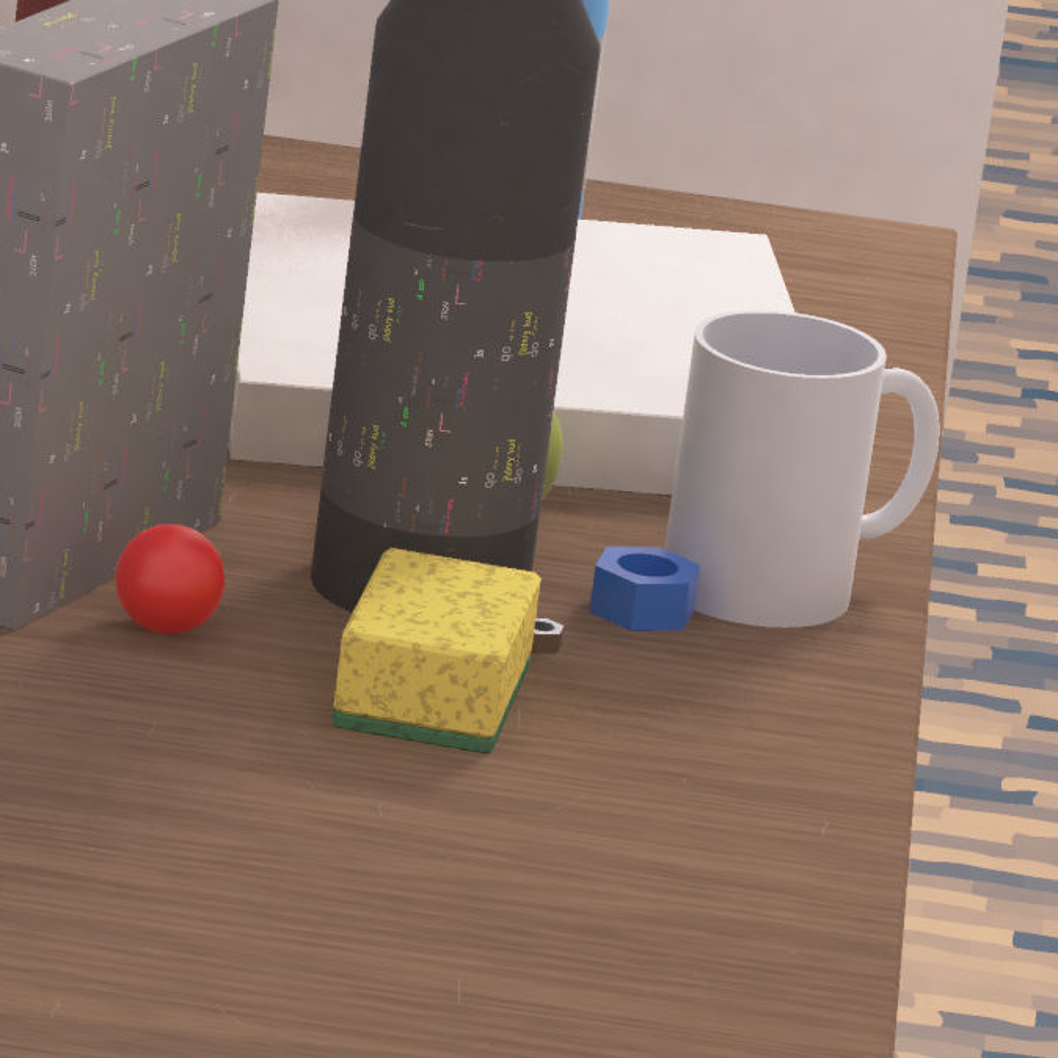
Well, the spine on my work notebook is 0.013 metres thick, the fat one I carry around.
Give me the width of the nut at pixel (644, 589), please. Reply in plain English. It measures about 0.04 metres.
